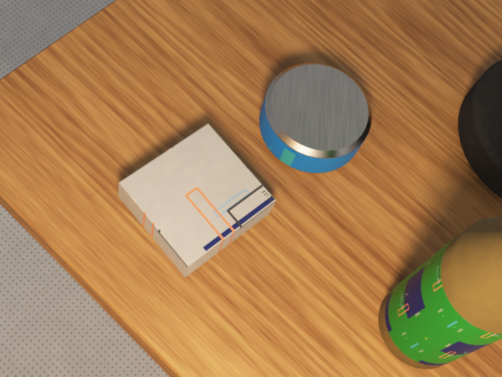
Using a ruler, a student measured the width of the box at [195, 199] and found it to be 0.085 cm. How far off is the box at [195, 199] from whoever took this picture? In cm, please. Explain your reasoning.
0.085 cm can't be right, so I'll go by the picture.
Real size: about 8.5 cm
Edges: (148, 232), (241, 161)
Apparent size = sqrt((241 - 148)^2 + (232 - 161)^2) = 117 px
Focal length: about 710 px
Distance = focal length * real size / apparent size = 710 * 8.5 / 117 = 51.6 cm
